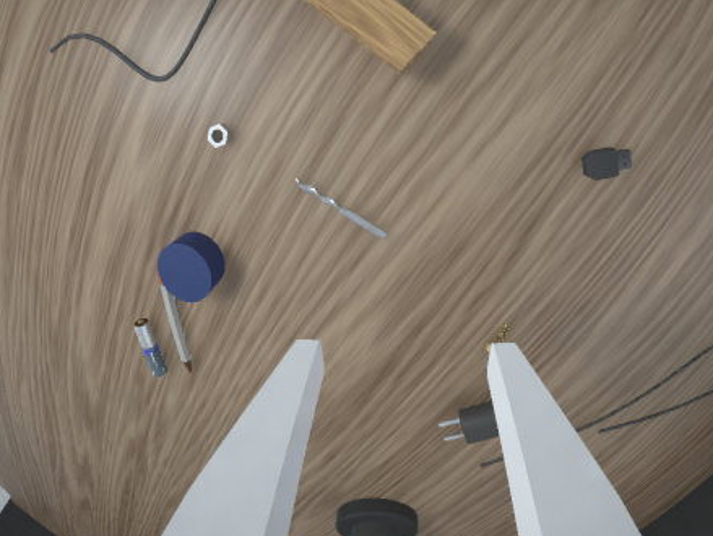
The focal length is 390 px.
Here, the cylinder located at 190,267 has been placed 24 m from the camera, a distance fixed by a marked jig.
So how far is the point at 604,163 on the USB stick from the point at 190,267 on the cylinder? About 26.7 cm apart.
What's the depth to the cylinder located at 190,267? 24 m can't be right. It looks like about 24.1 cm.
